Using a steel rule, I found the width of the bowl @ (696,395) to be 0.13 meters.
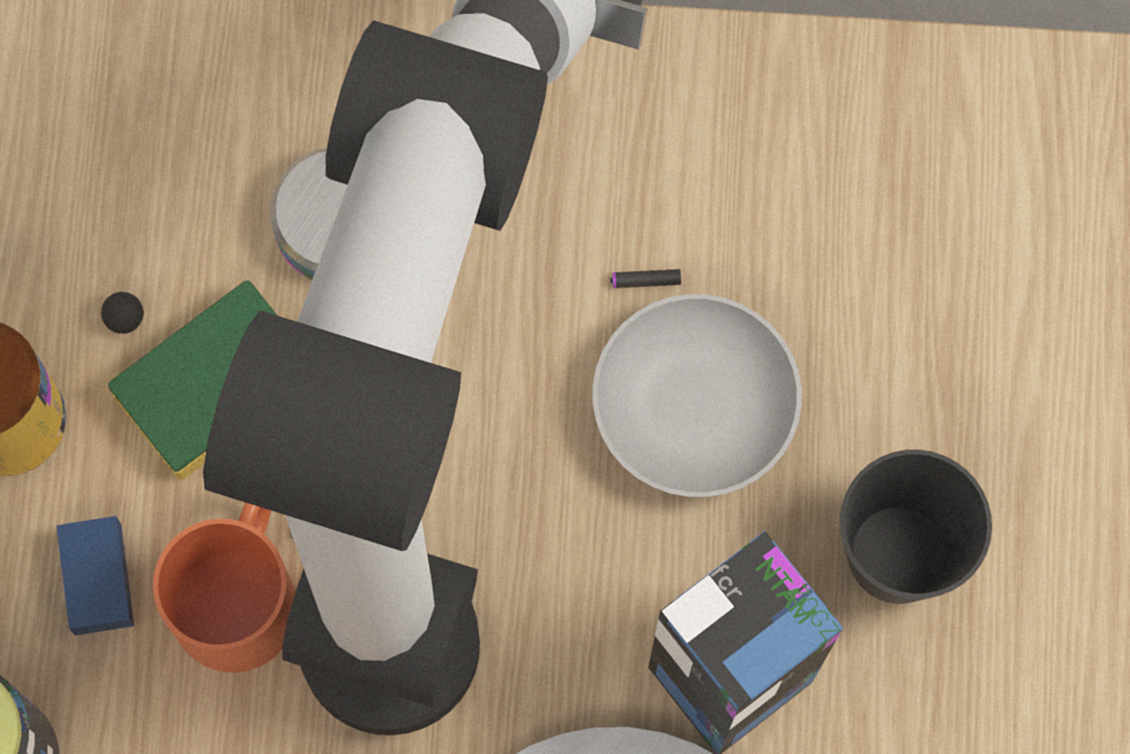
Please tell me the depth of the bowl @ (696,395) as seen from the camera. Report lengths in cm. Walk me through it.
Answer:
Actual span = 13.0 cm (given)
Opposite edges: (593, 395), (801, 395)
Apparent span = 801 − 593 = 208 px
Focal length ≈ 2990 px
Distance from the camera = focal length × actual span / apparent span = 2990 × 13.0 / 208 = 186.9 cm
